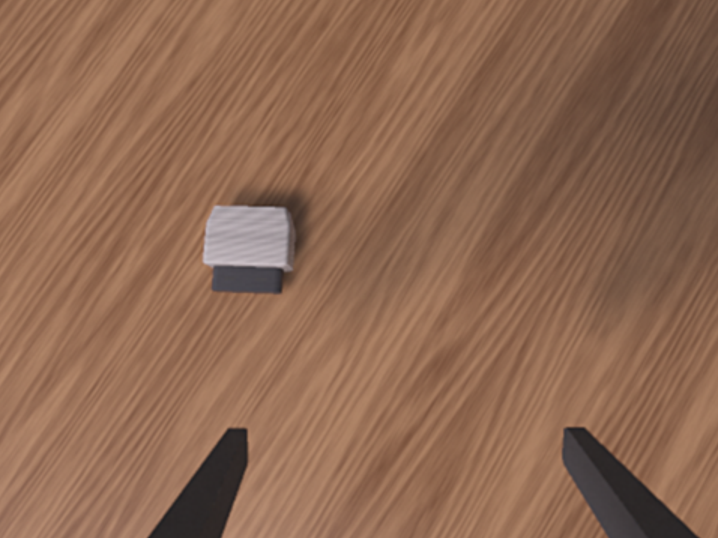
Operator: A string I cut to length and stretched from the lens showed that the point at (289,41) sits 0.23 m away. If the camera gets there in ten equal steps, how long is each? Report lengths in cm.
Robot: 2.3
